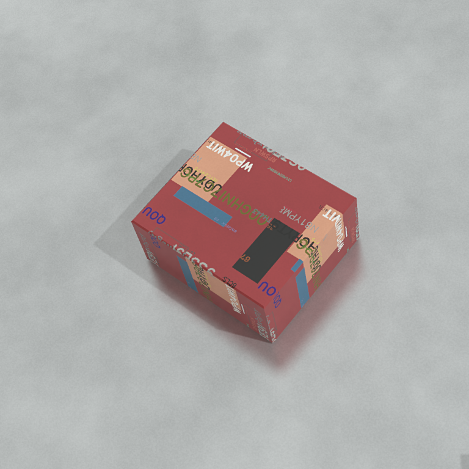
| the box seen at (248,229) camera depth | 18.8 inches. |
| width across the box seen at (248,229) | 3.5 inches. |
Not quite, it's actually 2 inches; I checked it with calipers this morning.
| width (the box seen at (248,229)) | 2 inches. |
